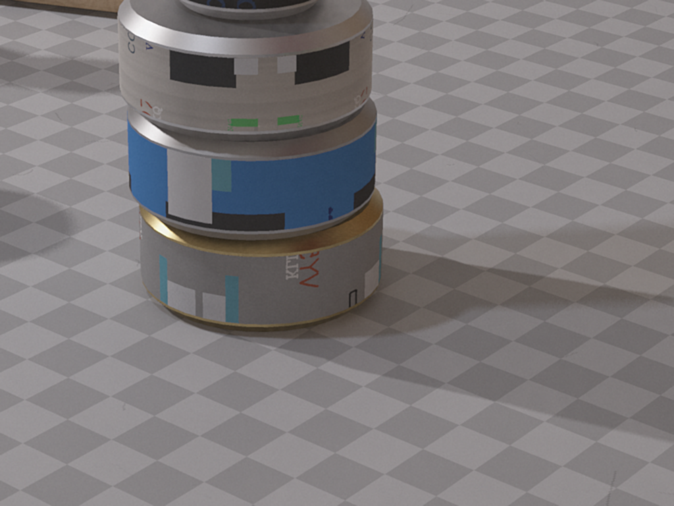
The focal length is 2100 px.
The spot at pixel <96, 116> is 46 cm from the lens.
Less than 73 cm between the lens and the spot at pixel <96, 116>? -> Yes.
